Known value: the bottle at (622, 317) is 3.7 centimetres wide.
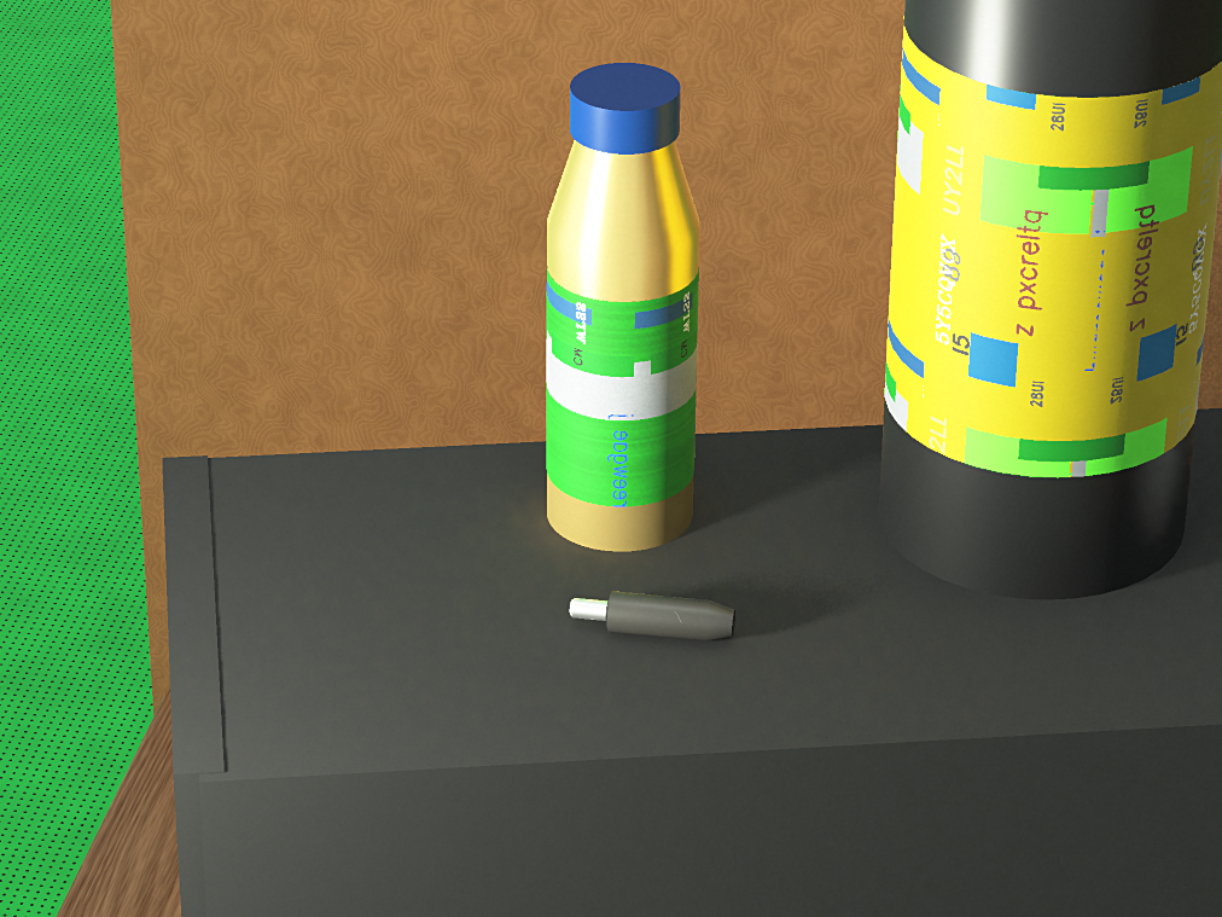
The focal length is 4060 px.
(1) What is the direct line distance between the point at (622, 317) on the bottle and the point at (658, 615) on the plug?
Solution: Approximately 7.4 centimetres.
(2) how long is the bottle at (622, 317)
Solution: Approximately 12.5 centimetres.
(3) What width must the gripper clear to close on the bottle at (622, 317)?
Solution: 3.7 centimetres.
